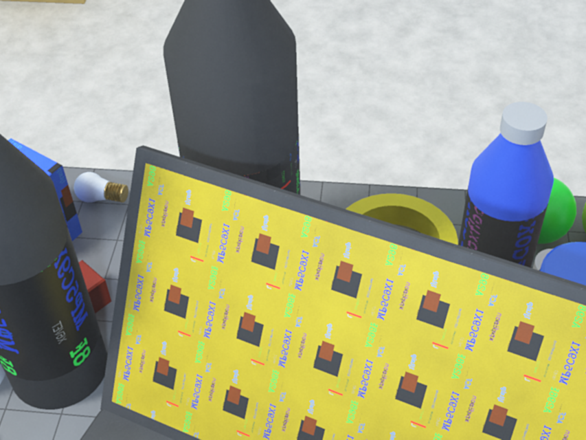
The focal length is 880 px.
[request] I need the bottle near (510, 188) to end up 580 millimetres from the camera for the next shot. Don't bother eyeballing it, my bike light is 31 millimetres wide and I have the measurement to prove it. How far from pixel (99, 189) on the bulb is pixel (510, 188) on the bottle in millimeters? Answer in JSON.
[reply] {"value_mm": 370}
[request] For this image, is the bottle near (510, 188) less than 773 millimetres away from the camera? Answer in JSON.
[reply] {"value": true}
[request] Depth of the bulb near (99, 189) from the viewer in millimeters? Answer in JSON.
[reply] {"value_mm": 795}
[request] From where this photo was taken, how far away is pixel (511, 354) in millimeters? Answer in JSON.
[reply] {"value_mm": 520}
